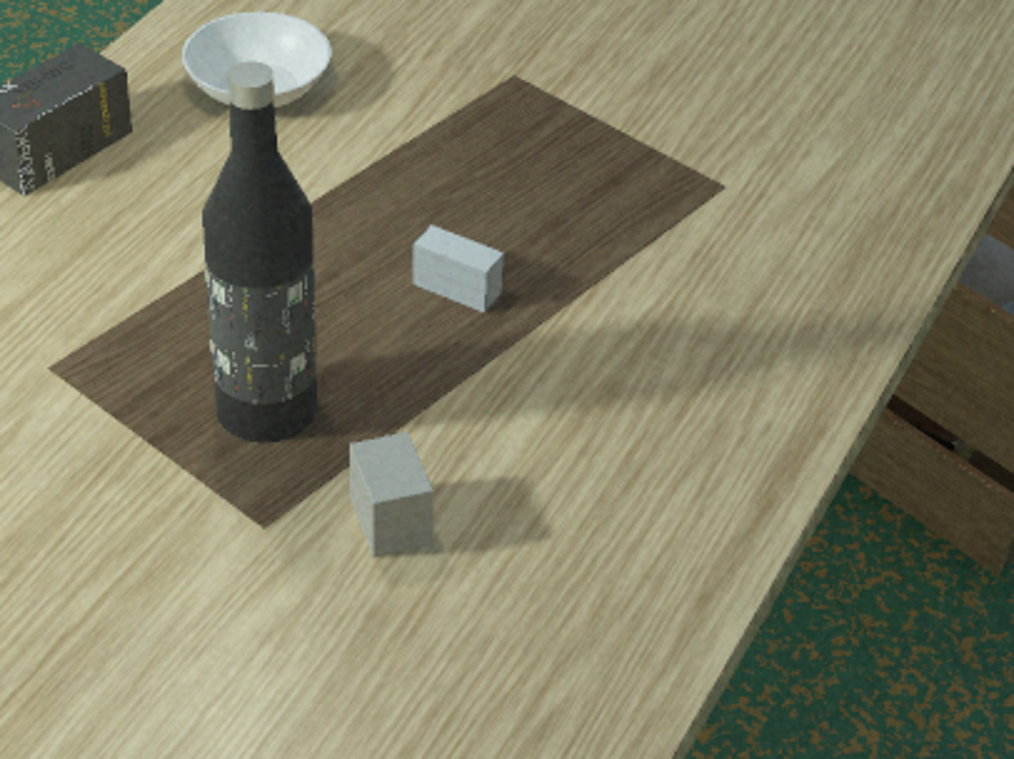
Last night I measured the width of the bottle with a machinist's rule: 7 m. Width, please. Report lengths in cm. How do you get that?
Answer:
7 m can't be right, so I'll go by the picture.
Distance from the camera ≈ 137.3 cm
Opposite edges: (207, 254), (311, 249)
Size in the image = √((311 − 207)² + (254 − 249)²) = 104 px
Focal length ≈ 2000 px
Actual size = distance from the camera × size in the image ÷ focal length = 137.3 × 104 ÷ 2000 = 7.1 cm
